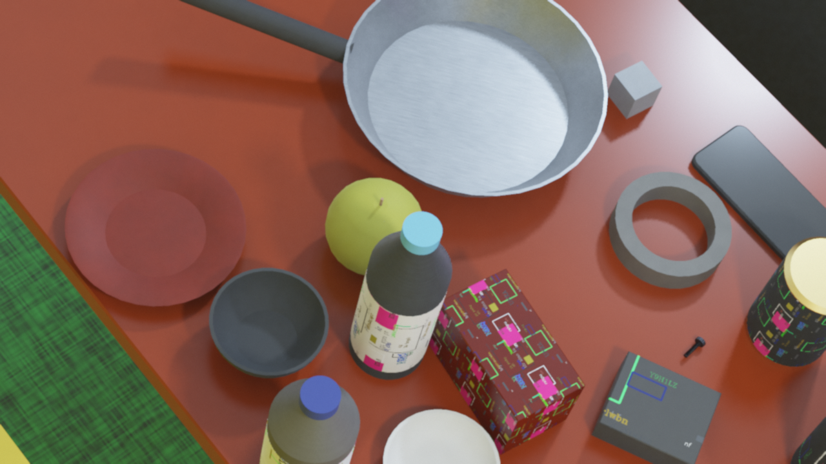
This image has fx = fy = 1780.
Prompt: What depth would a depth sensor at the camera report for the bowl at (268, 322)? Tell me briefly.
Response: 1.49 meters from the camera.

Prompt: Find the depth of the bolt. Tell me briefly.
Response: Estimated at 1.54 meters.

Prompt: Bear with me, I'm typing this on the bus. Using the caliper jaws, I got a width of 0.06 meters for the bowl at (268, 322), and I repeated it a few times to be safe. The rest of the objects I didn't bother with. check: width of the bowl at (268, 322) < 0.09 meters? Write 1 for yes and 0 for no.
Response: 1

